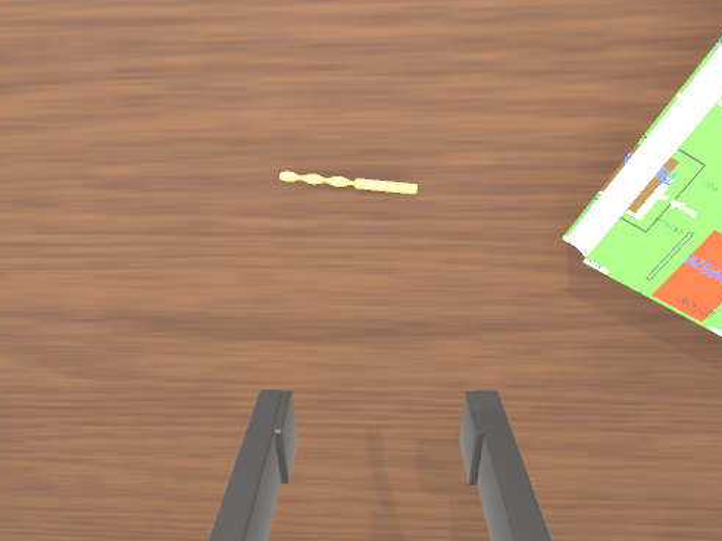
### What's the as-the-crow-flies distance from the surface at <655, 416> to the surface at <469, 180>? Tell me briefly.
Around 0.199 m, point to point.

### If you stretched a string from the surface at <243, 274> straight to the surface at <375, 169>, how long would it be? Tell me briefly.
Roughly 0.093 m in a straight line.

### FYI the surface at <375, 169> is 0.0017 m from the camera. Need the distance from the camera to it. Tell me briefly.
That 0.0017 m doesn't fit this picture. I'd estimate 0.216 m.

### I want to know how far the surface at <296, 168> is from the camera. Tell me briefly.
Maybe 0.217 m.

